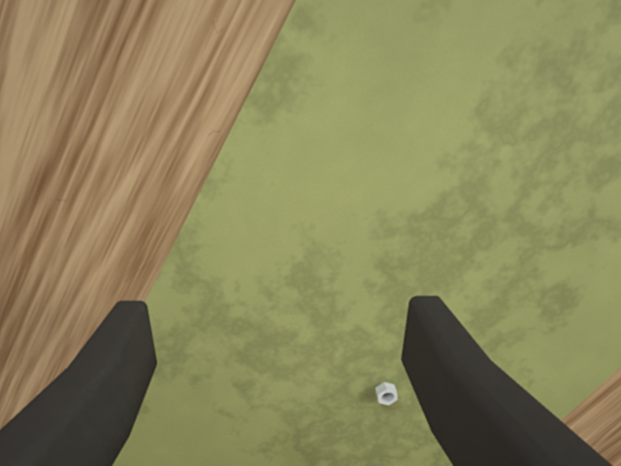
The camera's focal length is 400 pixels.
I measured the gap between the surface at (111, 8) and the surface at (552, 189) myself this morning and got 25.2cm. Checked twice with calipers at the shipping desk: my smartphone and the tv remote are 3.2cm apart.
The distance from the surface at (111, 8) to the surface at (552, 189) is 25.2cm.
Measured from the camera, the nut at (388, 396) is 29.4cm away.
